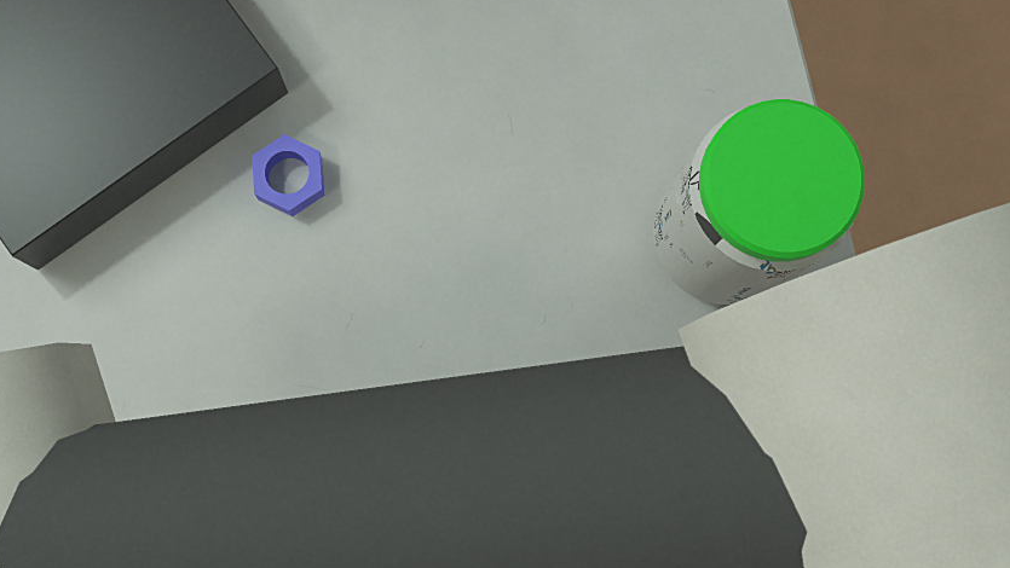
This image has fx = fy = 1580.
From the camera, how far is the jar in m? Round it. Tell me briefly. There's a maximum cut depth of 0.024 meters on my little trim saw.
Looks like 0.62 meters.

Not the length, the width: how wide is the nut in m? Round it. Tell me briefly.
0.04 meters

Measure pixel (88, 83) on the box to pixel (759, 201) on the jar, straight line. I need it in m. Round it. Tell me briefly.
Looks like 0.31 meters.

